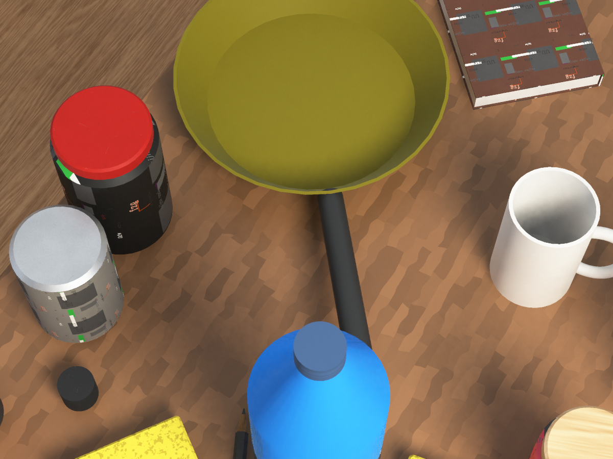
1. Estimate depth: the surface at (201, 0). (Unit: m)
Measured from the camera, the surface at (201, 0) is 2.162 meters away.
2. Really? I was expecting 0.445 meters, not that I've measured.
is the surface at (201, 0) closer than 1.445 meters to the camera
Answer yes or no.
no
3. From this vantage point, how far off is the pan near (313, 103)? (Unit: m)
Seen from the camera, the pan near (313, 103) lies at a depth of 1.162 meters.
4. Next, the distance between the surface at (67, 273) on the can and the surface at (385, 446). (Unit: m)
The 3D distance between the surface at (67, 273) on the can and the surface at (385, 446) comes to 0.282 meters.
